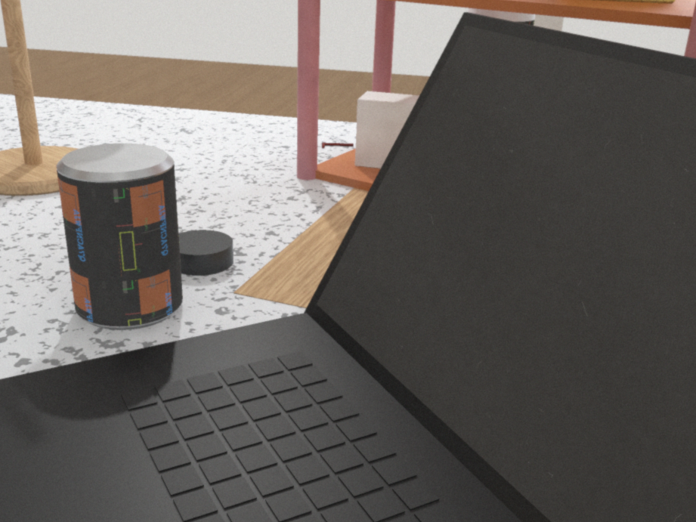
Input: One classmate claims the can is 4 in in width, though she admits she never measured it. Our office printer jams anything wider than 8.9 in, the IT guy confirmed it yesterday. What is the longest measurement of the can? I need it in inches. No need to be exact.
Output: 5 in.
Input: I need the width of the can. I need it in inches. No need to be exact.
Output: 3 in.
